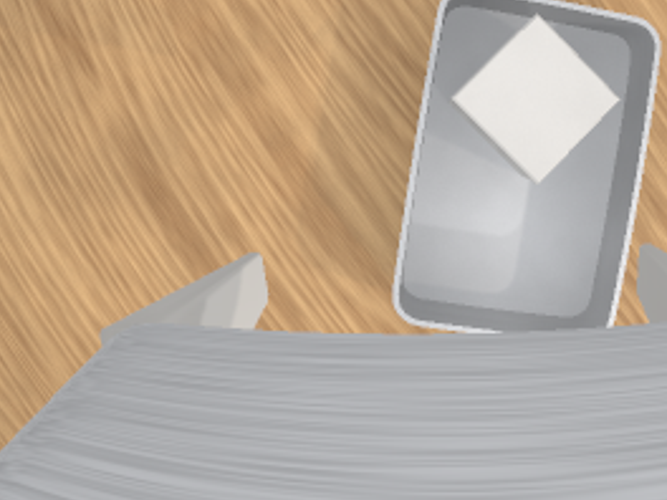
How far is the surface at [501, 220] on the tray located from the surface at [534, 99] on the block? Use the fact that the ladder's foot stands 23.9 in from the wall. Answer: 2.5 in.
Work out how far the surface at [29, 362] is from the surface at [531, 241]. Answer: 10.3 in.
